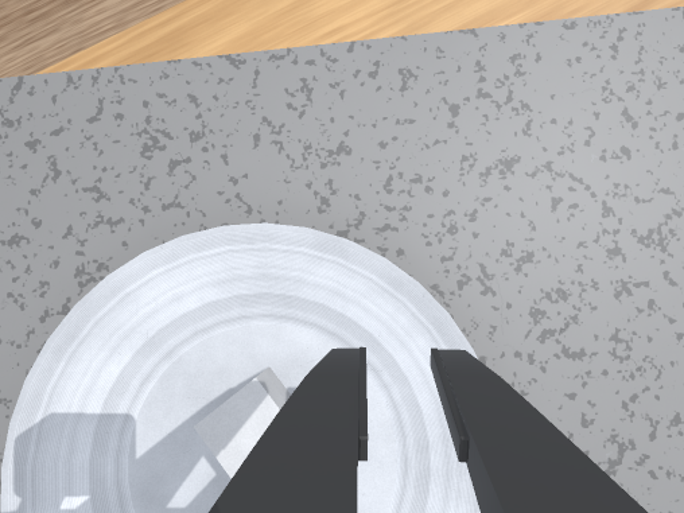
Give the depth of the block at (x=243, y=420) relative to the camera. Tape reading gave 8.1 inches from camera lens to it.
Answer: I'll go with the given 8.1 inches.
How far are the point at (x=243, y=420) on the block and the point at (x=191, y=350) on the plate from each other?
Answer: 2 inches
